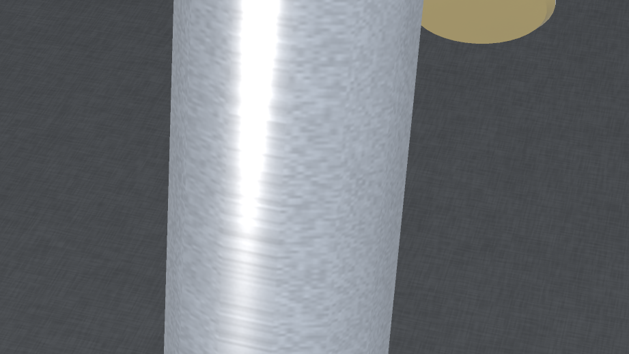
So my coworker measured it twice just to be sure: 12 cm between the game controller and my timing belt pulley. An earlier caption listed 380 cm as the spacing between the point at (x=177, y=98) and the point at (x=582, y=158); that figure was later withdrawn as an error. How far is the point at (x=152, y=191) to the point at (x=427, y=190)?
37.3 cm
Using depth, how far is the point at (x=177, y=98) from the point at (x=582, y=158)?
200.4 cm
